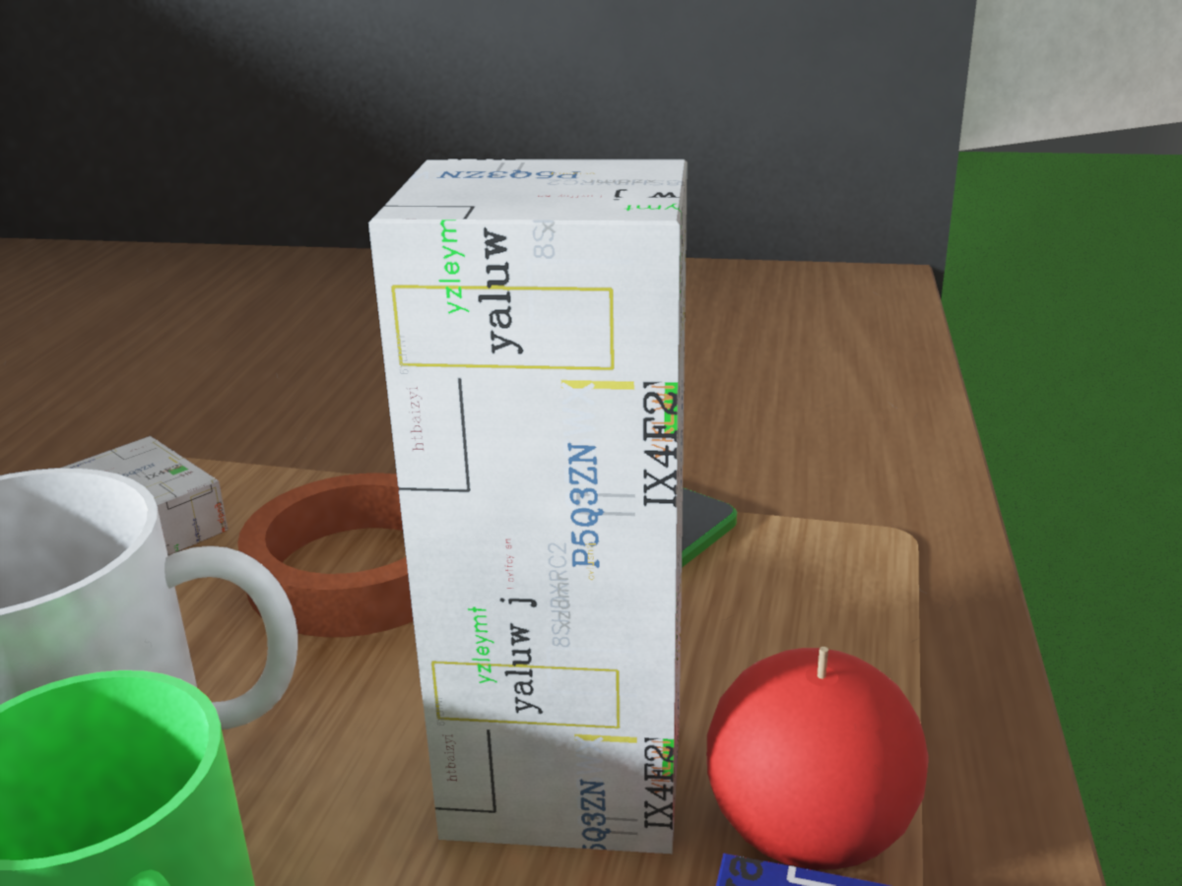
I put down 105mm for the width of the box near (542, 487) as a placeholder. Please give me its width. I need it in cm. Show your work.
Depth ≈ 32.5 cm
Edges: (401, 506), (682, 506)
Apparent span = 682 - 401 = 281 px
Focal length ≈ 1170 px
Actual span = depth * apparent span / focal length = 32.5 * 281 / 1170 = 7.8 cm
